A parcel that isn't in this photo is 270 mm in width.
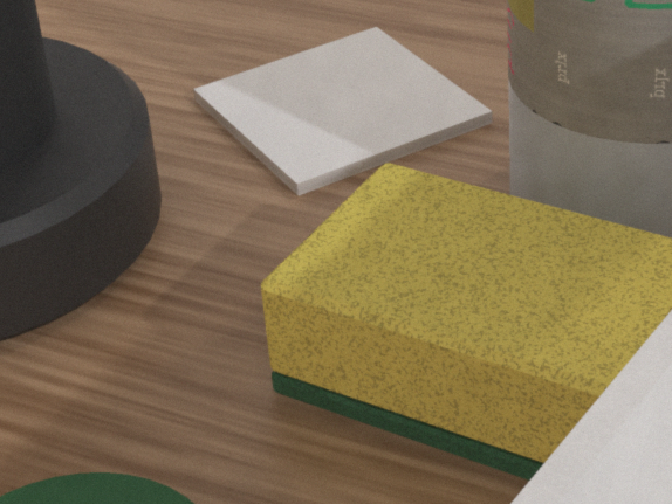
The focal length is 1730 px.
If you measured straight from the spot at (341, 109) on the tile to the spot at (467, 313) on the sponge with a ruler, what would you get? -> I get 152 mm.
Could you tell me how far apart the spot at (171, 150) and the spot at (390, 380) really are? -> It comes to 151 mm.
